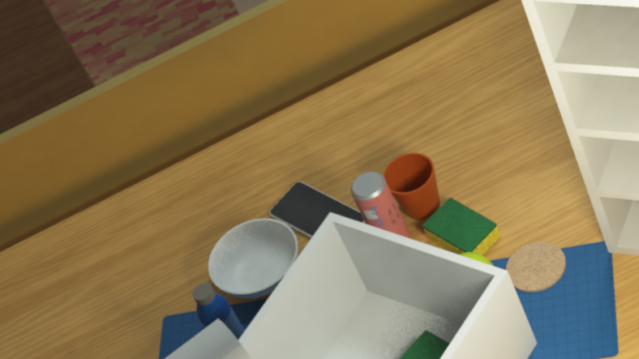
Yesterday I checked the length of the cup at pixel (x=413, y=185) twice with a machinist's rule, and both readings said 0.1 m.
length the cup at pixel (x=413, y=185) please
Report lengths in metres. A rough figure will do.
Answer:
From what you told me, 0.1 m.
